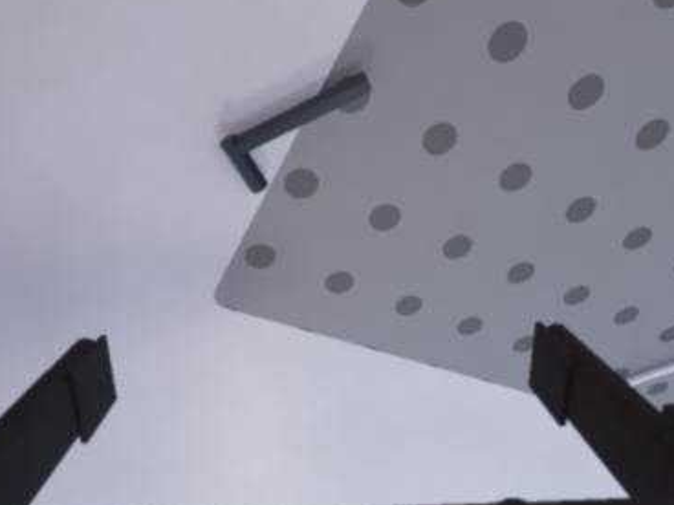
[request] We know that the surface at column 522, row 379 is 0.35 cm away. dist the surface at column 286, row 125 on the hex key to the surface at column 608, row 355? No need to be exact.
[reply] 0.27 metres
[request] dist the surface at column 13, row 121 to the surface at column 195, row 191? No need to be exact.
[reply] 0.07 metres
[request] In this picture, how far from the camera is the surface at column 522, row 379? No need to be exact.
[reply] Roughly 0.35 metres. The 0.35 cm figure must have the wrong number or unit.
